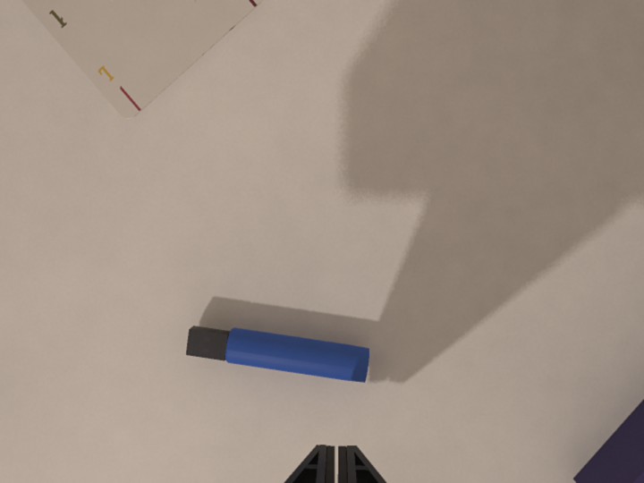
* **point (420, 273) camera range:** 7 inches
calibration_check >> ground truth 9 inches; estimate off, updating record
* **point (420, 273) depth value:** 9 inches
